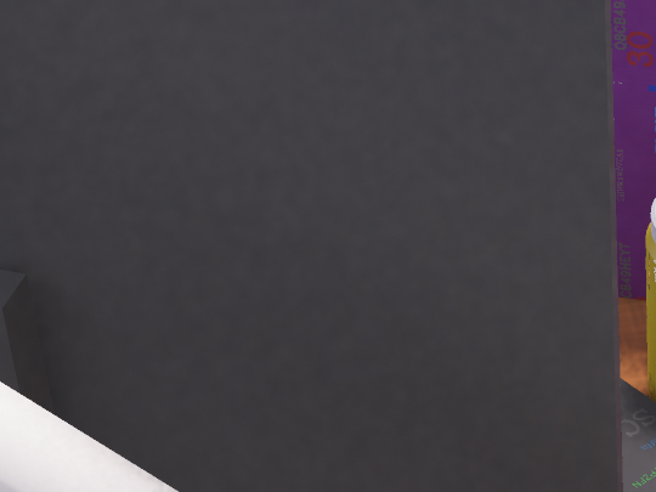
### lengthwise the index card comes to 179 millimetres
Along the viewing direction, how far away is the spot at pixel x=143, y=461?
Depth: 1249 millimetres.

